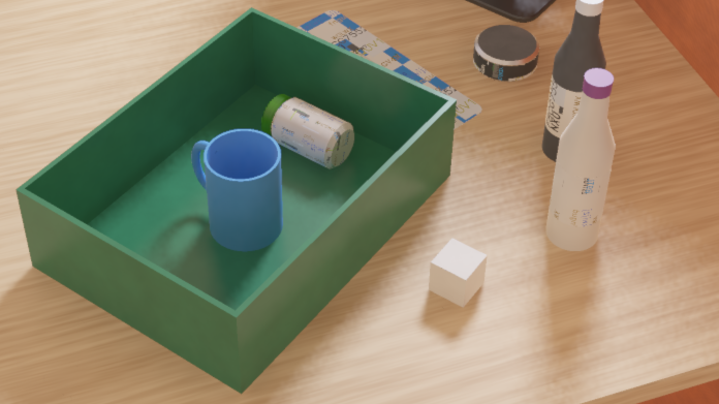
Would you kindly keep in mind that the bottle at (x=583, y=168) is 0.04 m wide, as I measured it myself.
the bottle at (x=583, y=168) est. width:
0.04 m
